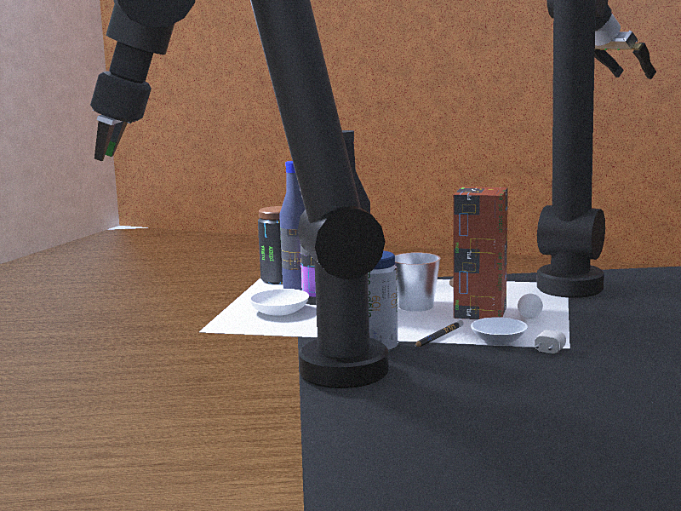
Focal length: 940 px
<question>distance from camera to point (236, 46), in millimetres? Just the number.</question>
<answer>5524</answer>
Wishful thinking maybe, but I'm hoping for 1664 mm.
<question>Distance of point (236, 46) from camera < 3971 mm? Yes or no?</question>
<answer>no</answer>
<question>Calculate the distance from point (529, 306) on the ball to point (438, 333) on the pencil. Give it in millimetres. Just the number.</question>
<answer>167</answer>
